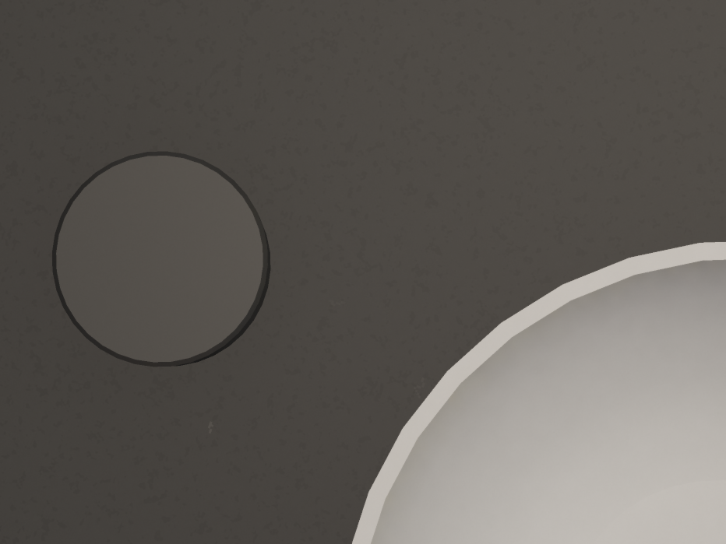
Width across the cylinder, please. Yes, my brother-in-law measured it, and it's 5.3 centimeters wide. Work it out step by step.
Actual size = 5.3 cm, as given
So the width is 5.3 cm.
